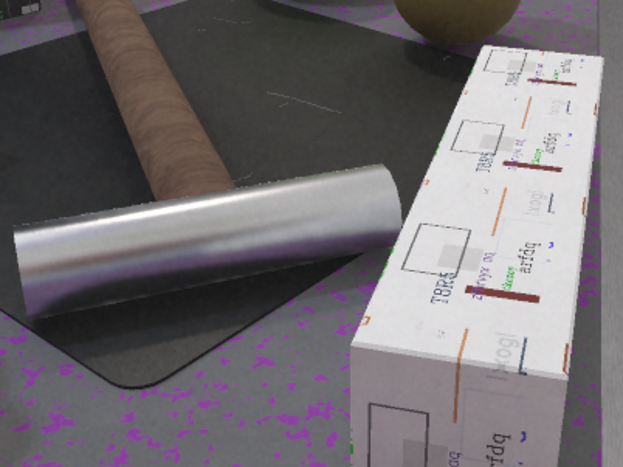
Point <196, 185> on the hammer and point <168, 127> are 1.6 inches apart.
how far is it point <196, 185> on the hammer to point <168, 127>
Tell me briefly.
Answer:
Measured point to point, point <196, 185> on the hammer and point <168, 127> are 1.6 inches apart.
